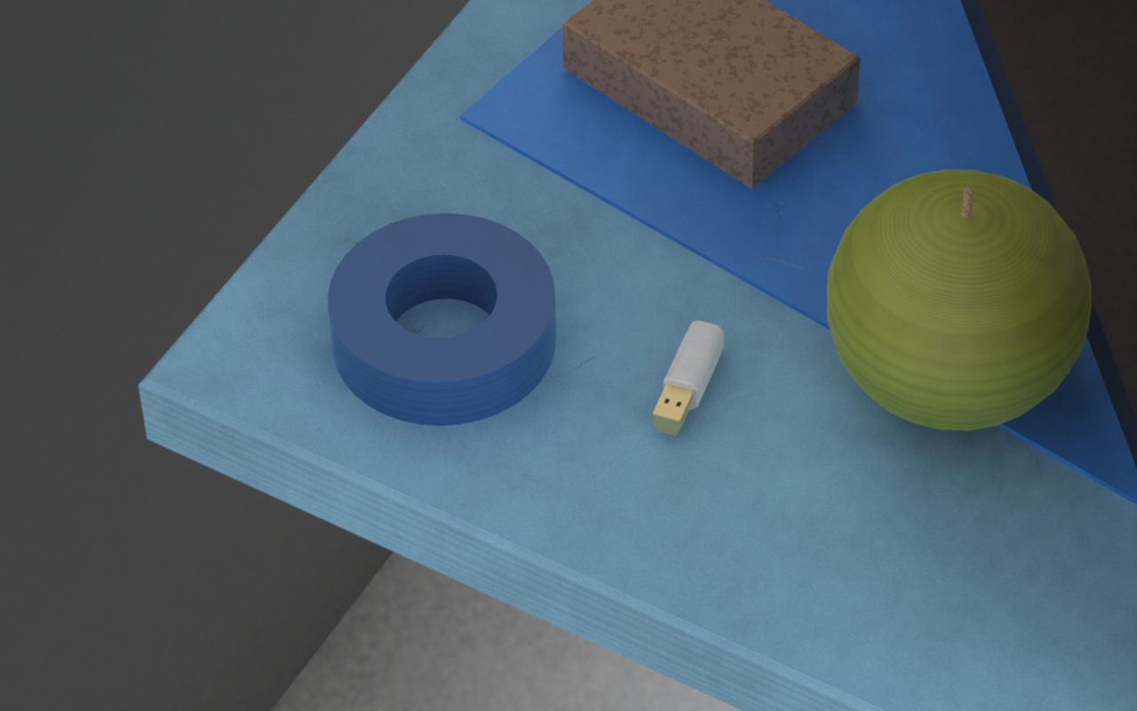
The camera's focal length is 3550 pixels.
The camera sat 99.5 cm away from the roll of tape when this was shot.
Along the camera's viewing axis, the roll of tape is 99.5 cm out.
